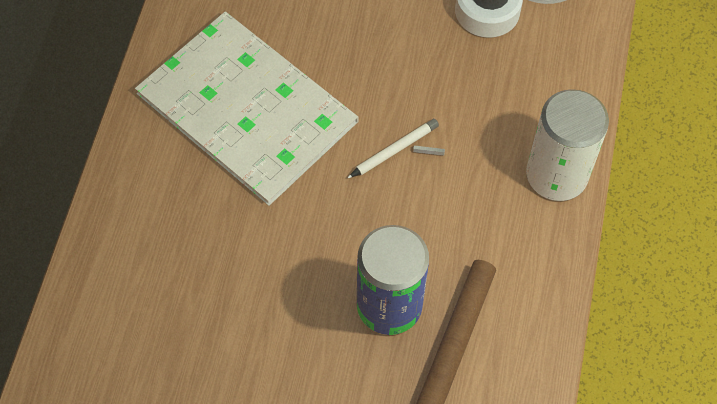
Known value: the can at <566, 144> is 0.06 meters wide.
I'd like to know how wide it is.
0.06 meters
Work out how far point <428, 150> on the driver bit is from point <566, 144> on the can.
0.17 meters
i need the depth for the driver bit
1.25 meters
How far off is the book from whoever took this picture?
1.27 meters
